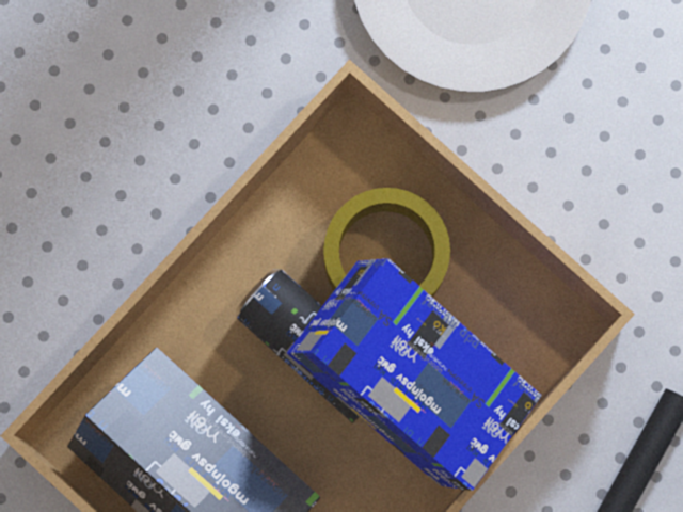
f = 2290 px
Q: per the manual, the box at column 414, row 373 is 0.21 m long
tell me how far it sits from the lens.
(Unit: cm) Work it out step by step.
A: Physical size ≈ 21.0 cm (from the question)
Opposite edges: (328, 298), (502, 449)
Size in pixels = √((502 − 328)² + (449 − 298)²) = 230 px
Distance = focal length × physical size / size in pixels = 2290 × 21.0 / 230 = 209.1 cm
